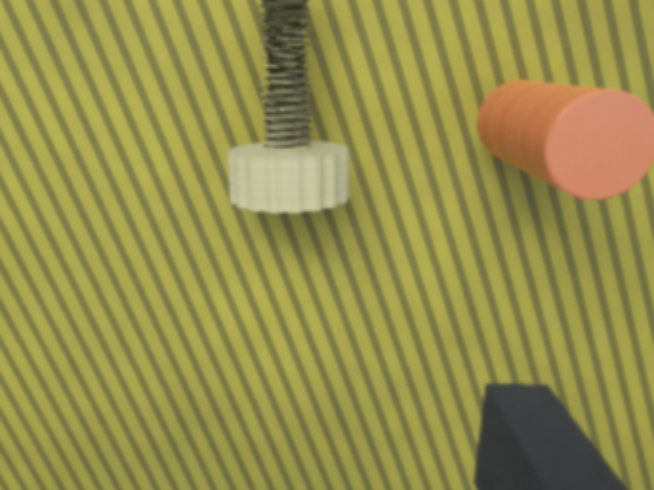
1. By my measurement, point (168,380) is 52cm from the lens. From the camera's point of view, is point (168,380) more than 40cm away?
Yes.
